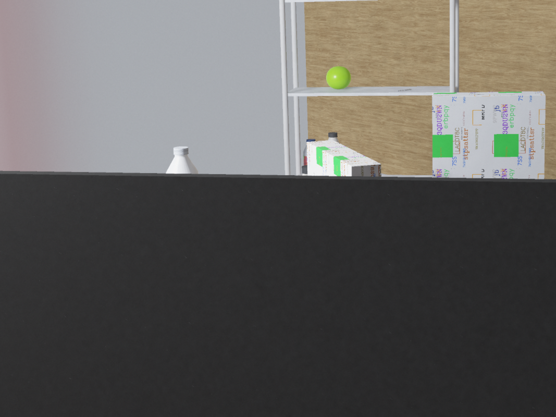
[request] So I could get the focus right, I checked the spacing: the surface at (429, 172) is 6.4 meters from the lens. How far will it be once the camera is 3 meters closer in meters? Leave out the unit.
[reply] 3.4
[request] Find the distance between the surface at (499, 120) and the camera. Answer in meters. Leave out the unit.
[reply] 1.97
